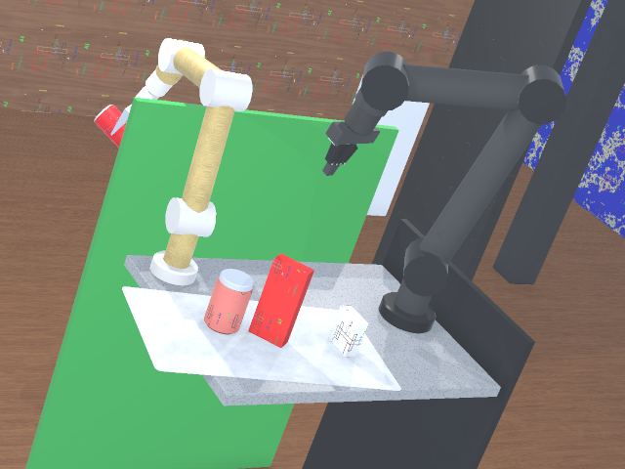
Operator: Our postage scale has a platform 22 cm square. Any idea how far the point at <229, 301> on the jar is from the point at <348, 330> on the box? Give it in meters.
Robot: 0.29
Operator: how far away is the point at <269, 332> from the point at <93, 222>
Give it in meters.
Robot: 2.14
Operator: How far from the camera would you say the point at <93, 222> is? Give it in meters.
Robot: 4.91
